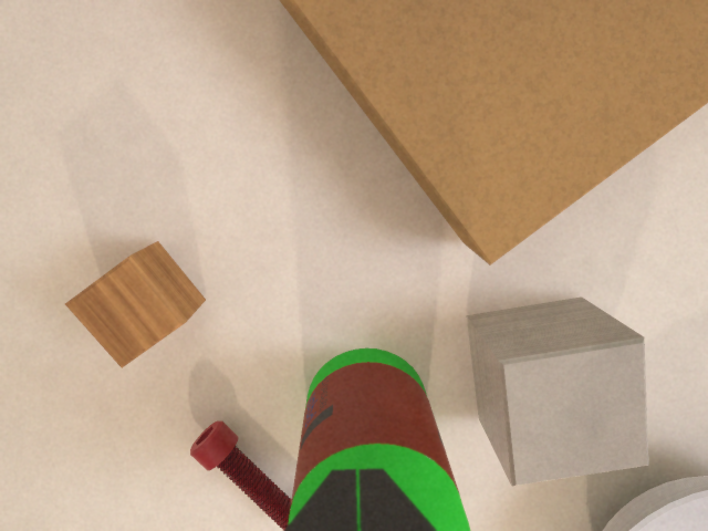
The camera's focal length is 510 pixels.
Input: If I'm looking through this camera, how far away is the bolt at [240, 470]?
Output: 8.8 inches
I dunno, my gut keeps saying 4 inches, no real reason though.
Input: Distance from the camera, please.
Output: 8.8 inches
